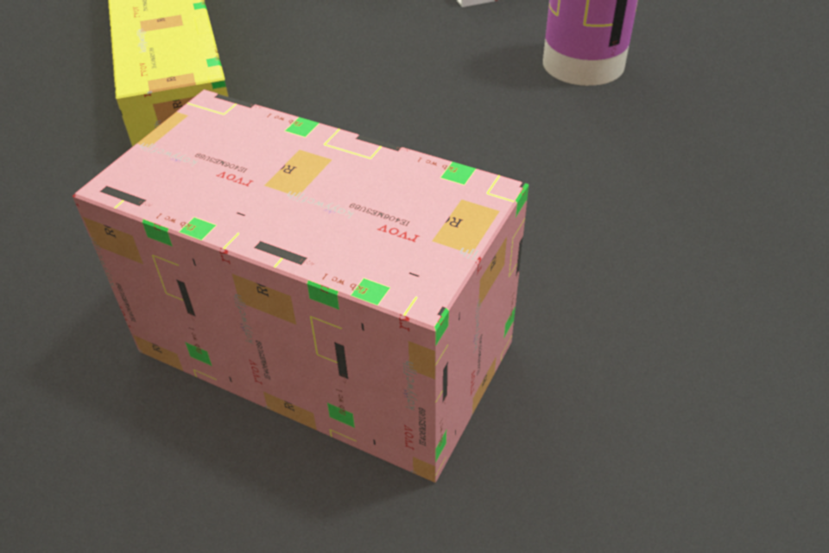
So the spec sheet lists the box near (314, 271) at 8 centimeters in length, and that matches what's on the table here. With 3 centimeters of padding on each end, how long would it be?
14 centimeters

